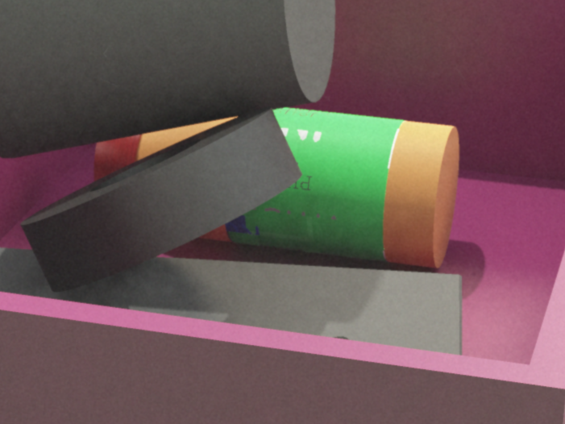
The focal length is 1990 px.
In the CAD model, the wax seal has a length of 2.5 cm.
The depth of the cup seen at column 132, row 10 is 50.7 cm.
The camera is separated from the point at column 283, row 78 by 51.5 cm.
